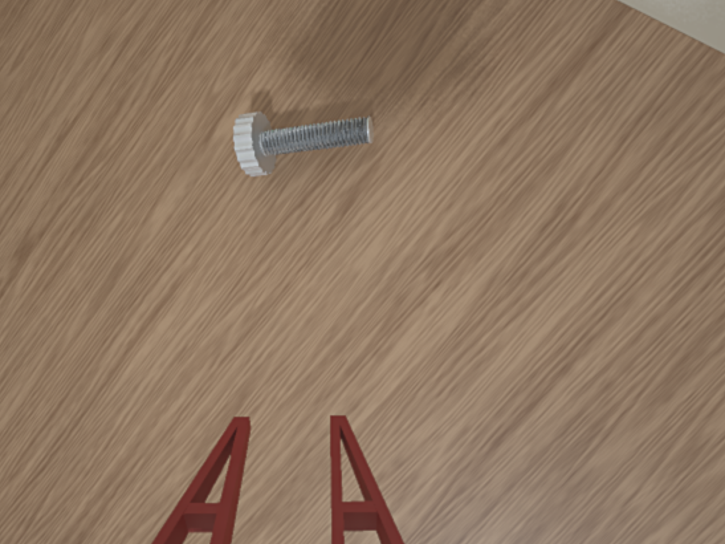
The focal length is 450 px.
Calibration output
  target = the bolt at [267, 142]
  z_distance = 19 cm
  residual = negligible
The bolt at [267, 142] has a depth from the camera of 19 cm.
